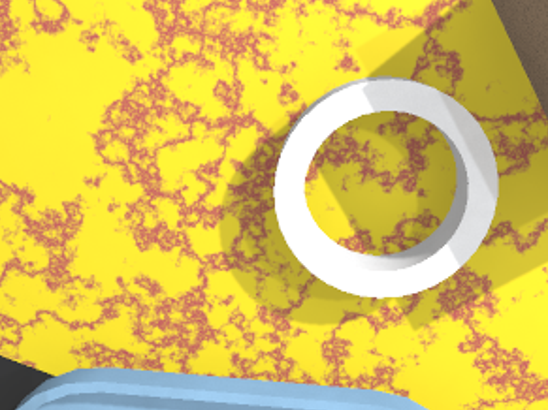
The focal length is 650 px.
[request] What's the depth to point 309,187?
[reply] Somewhere near 13 in.
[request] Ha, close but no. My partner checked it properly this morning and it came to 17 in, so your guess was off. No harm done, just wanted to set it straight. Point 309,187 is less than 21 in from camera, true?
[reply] Yes
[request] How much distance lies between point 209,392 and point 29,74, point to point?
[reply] It comes to 9 in.
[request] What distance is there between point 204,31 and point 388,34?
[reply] It comes to 4 in.
